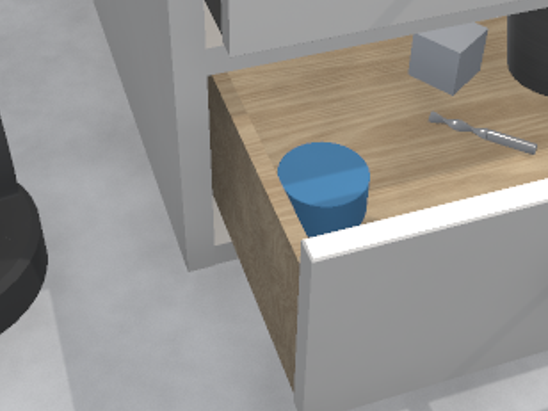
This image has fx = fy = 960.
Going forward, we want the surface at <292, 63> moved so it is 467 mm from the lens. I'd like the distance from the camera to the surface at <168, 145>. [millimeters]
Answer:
495 mm
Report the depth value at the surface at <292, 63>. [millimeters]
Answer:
629 mm
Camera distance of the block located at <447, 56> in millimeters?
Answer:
591 mm
